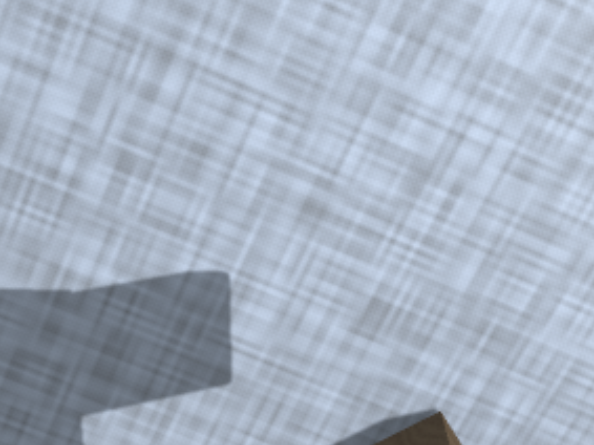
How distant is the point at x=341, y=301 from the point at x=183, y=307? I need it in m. approx. 0.03 metres
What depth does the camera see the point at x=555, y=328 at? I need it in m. approx. 0.193 metres
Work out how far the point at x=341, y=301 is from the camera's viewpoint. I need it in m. approx. 0.191 metres
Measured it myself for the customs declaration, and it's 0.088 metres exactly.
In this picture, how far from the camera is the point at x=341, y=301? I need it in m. 0.088 metres
